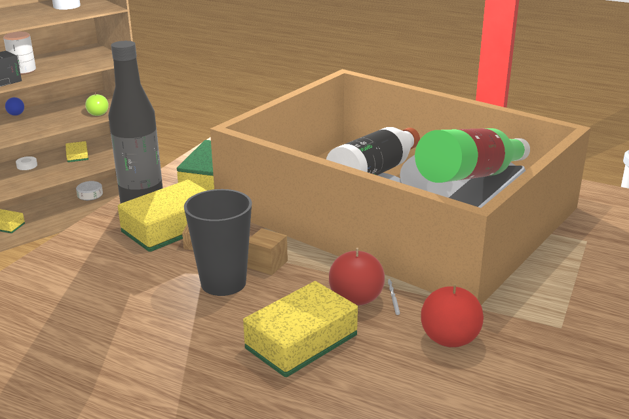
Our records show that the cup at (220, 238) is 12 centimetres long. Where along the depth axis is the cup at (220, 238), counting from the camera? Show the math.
Actual size = 12.0 cm (your figure)
Edges: (217, 189), (217, 295)
Size in pixels = 295 - 189 = 106 px
Focal length ≈ 800 px
Distance from the camera = focal length * actual size / size in pixels = 800 * 12.0 / 106 = 90.6 cm
